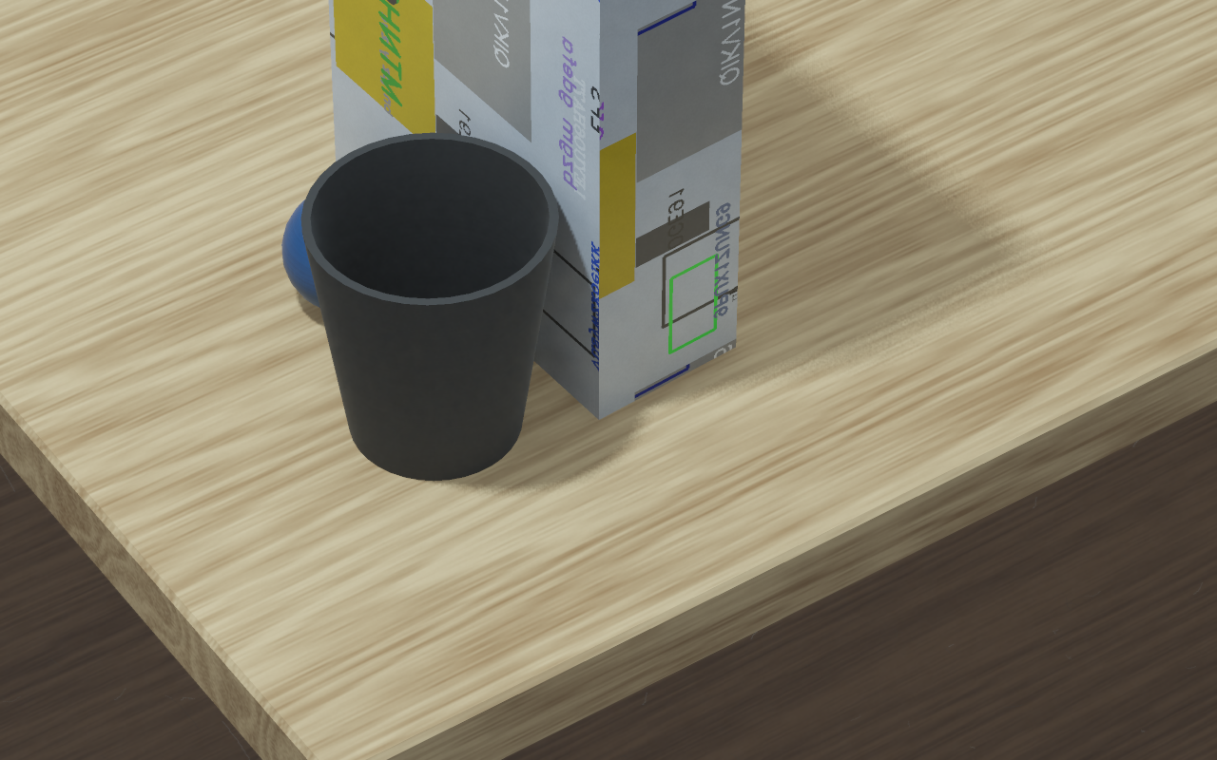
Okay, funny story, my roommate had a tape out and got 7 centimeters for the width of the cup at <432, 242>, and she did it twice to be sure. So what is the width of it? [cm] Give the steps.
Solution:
True size = 7.0 cm (given)
No estimate is needed, so the answer is 7.0 cm.
